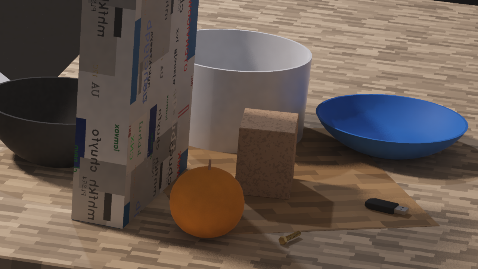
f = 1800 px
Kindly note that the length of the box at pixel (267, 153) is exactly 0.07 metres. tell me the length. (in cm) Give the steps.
Real size = 7.0 cm (given)
No estimate is needed, so the answer is 7.0 cm.
